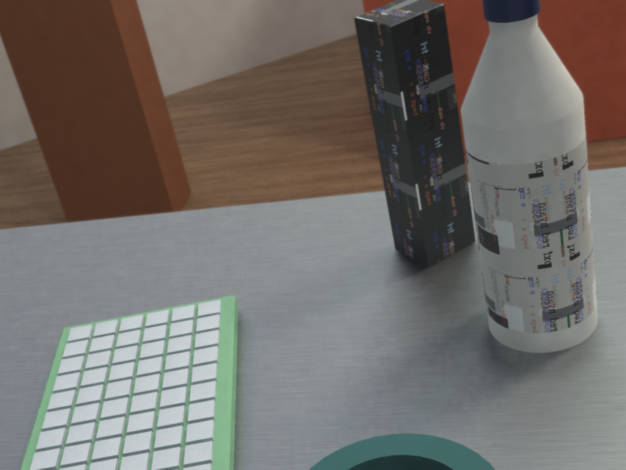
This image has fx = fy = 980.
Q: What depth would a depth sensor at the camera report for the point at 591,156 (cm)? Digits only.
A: 237.6
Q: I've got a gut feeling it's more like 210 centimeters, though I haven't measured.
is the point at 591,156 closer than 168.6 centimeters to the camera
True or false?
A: False.
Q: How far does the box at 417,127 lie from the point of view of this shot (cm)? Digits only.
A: 66.8
